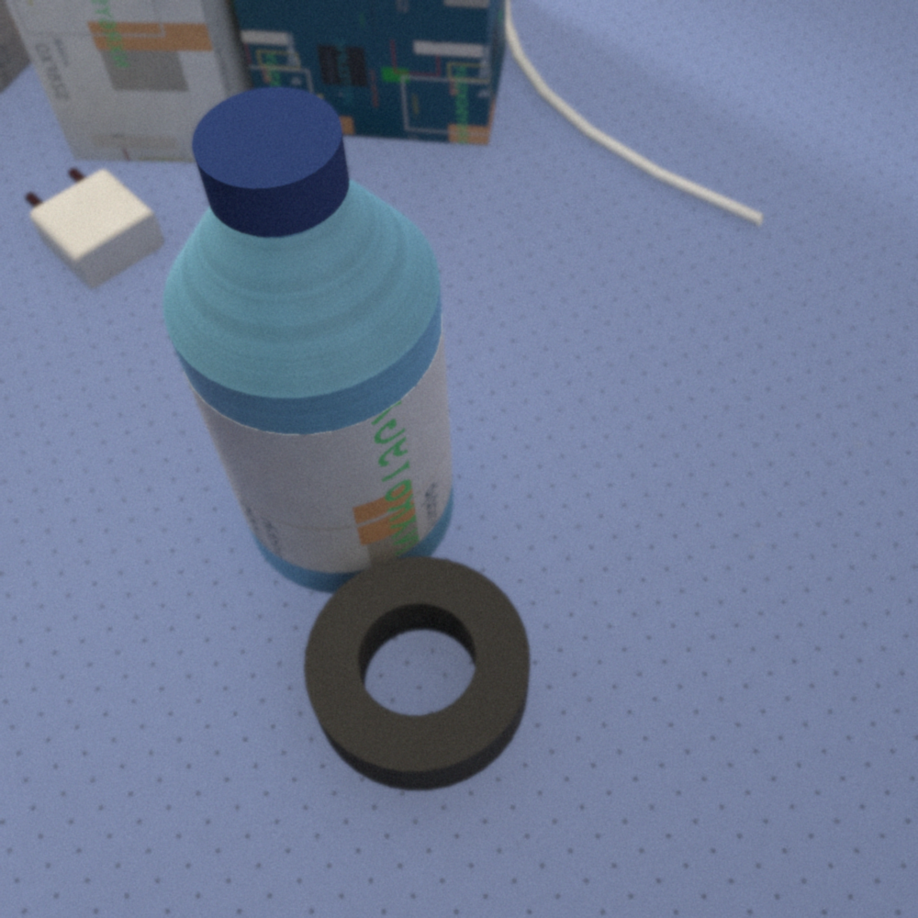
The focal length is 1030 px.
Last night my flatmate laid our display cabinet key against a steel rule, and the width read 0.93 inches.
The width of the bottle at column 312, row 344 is 2.5 inches.
